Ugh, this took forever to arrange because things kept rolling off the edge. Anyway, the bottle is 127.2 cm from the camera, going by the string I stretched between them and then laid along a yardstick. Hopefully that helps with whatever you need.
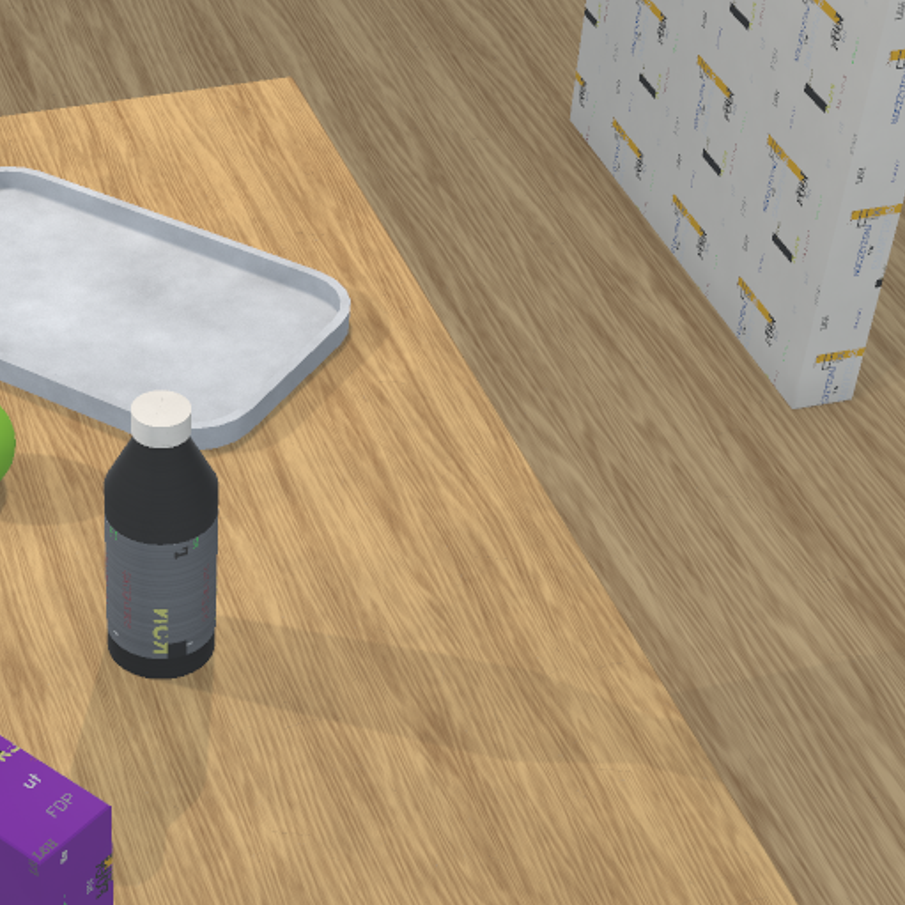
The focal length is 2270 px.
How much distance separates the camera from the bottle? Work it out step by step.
Depth ≈ 127.2 cm (given)
There's nothing to calculate: the depth is 127.2 cm.
